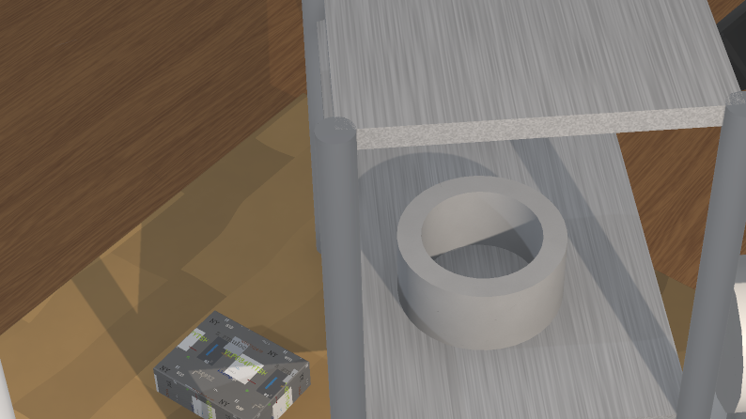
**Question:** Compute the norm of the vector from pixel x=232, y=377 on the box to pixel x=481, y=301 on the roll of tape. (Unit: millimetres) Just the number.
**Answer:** 368

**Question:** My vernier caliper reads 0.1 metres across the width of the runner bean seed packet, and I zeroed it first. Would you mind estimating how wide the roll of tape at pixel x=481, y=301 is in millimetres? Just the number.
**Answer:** 102

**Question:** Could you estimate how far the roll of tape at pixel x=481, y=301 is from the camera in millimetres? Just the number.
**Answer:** 989

